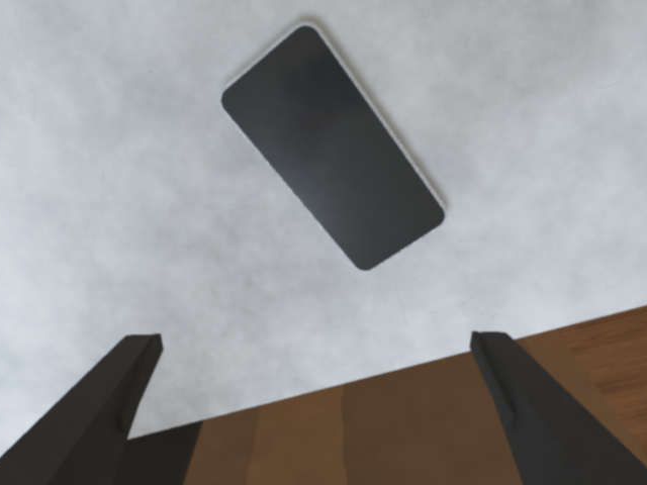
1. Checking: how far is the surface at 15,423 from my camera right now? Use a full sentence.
The distance from the camera to the surface at 15,423 is 16.1 inches.
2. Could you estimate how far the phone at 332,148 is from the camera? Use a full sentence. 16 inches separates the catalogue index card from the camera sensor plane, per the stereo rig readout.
The distance between the lens and the phone at 332,148 is 11.5 inches.
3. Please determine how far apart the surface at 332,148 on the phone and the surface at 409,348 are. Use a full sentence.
The straight-line distance between the surface at 332,148 on the phone and the surface at 409,348 is 6.7 inches.
